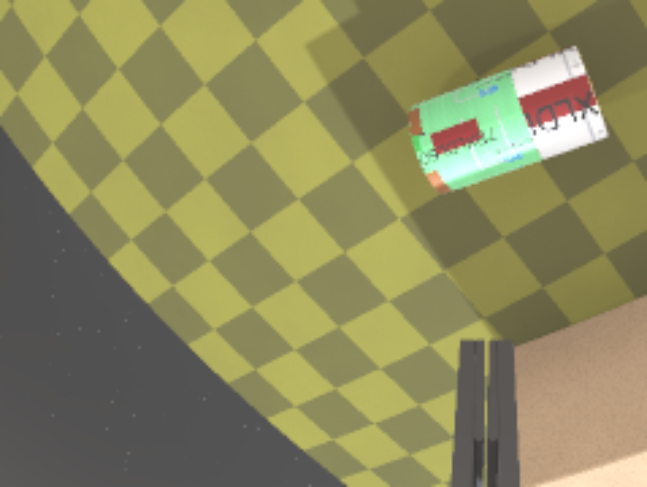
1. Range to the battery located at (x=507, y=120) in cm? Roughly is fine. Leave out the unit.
18
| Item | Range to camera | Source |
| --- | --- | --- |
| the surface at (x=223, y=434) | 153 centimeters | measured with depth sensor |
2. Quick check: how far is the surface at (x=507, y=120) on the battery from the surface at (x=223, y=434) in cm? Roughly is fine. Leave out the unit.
148
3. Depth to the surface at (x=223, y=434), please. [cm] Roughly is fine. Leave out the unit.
153
